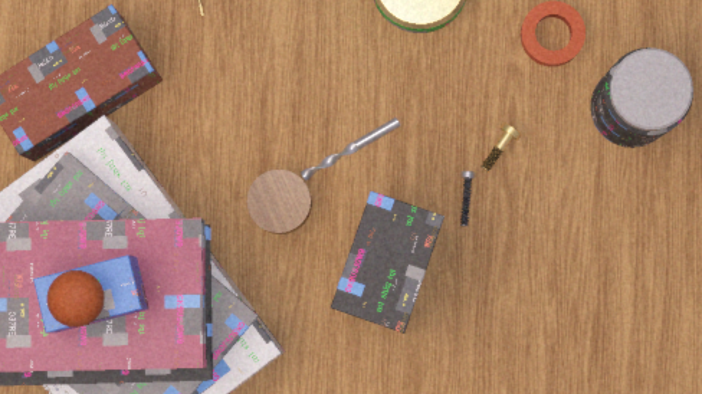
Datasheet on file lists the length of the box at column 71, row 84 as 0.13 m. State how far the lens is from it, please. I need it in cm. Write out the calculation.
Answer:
True size = 13.0 cm, as given
Opposite edges: (2, 127), (138, 41)
Size in pixels = √((138 - 2)² + (127 - 41)²) = 161 px
Focal length ≈ 2050 px
Distance from the camera = focal length × true size / size in pixels = 2050 × 13.0 / 161 = 165.5 cm
